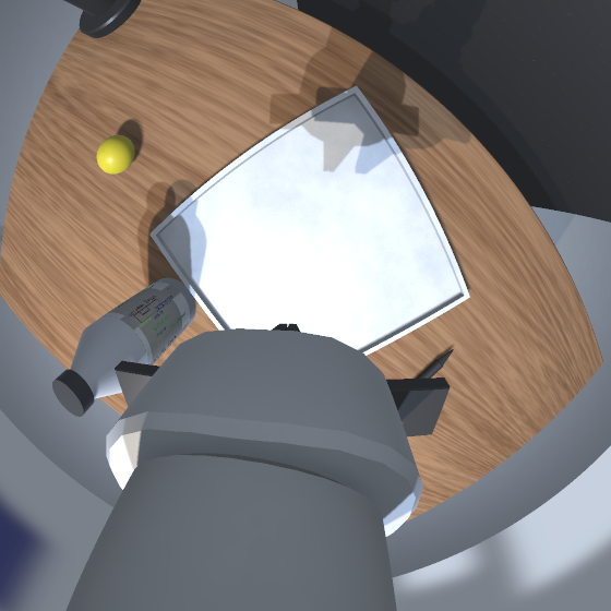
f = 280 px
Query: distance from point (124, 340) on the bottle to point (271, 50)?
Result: About 0.273 meters
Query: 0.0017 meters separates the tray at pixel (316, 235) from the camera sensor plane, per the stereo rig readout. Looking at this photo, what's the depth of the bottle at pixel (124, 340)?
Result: About 0.167 meters
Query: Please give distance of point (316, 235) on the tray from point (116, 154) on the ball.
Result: About 0.204 meters
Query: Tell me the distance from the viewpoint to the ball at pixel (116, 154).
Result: About 0.187 meters
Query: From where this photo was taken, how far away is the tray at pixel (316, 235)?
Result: About 0.24 meters, going by the photo. Is 0.0017 meters a typo?
